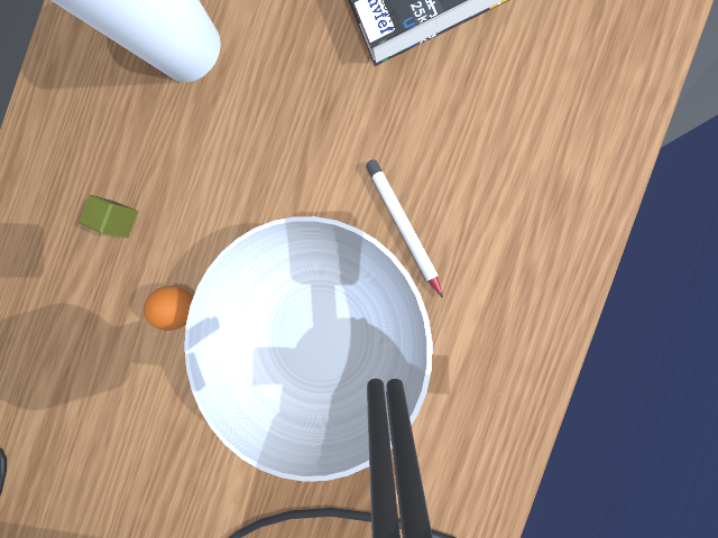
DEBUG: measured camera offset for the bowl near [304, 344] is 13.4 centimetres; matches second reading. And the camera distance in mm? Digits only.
134
